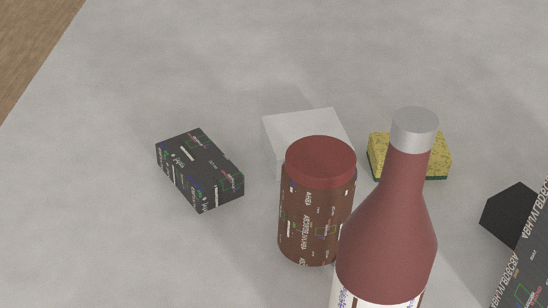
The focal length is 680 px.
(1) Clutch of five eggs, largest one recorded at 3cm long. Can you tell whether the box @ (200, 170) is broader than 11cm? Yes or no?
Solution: no
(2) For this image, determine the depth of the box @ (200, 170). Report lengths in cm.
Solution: approximately 82cm
